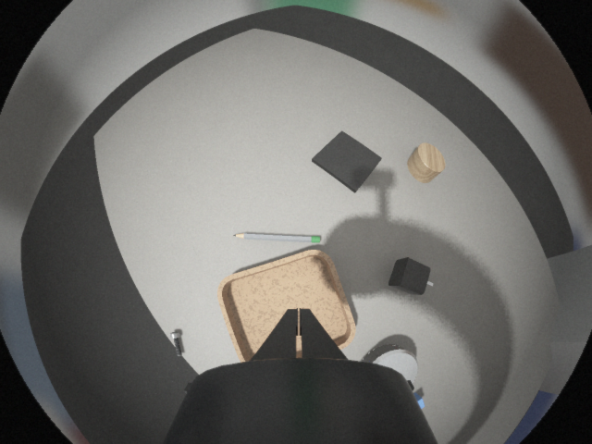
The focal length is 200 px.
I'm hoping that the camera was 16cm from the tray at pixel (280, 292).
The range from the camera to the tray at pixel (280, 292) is 23.9cm.
